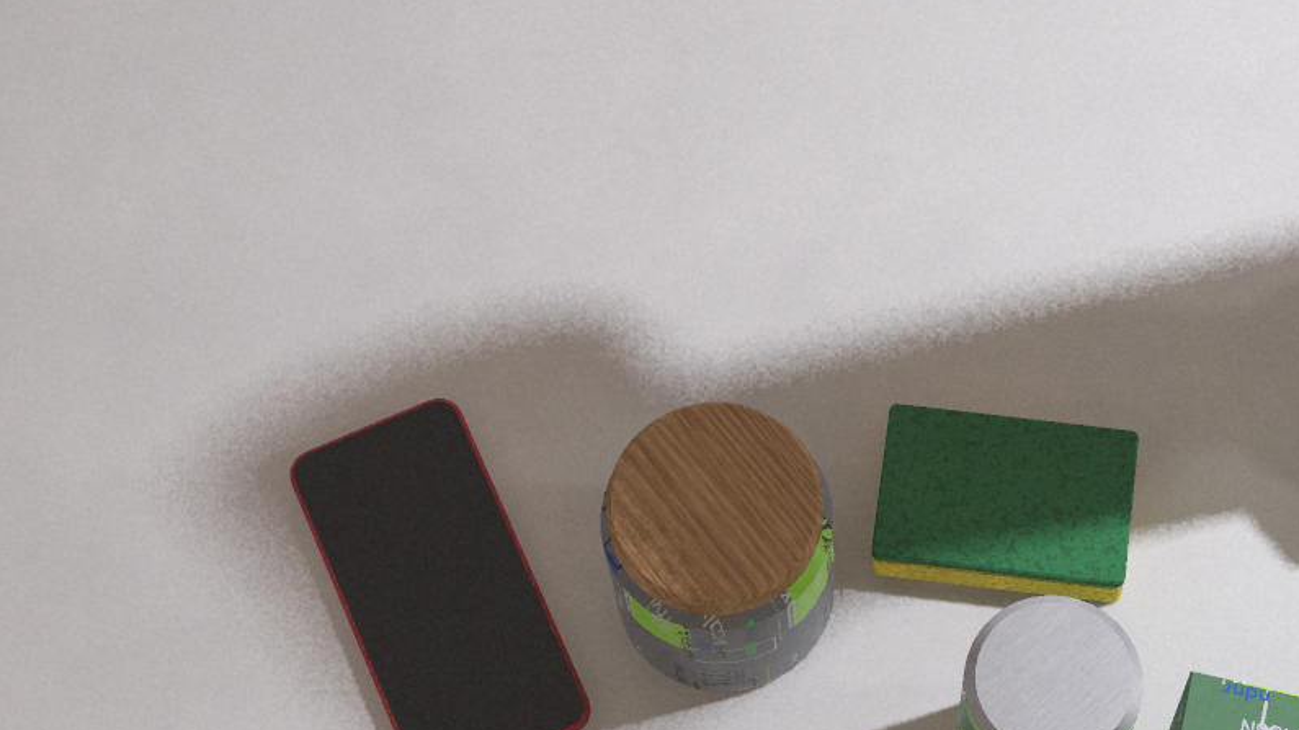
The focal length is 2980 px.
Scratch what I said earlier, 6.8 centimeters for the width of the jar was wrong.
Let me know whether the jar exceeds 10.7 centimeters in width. No
